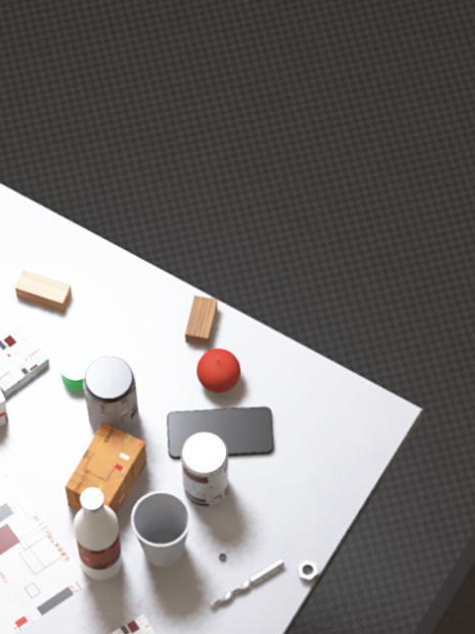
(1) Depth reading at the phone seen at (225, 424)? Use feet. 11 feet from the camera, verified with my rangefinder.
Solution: 11 feet
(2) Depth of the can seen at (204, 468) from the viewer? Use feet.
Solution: 10.6 feet
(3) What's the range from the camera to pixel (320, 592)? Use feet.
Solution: 13.1 feet
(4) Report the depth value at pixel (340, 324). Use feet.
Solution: 13.8 feet
